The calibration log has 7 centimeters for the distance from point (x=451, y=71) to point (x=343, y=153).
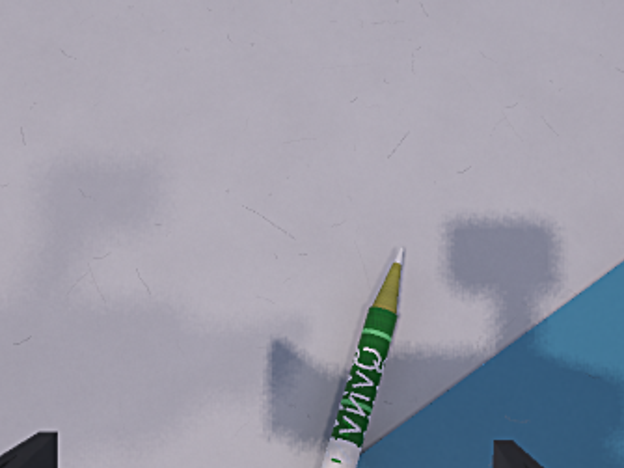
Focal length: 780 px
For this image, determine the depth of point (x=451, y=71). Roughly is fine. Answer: 37 centimeters.
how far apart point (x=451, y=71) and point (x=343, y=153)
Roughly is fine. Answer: 7 centimeters.
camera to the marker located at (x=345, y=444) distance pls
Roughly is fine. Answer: 29 centimeters.
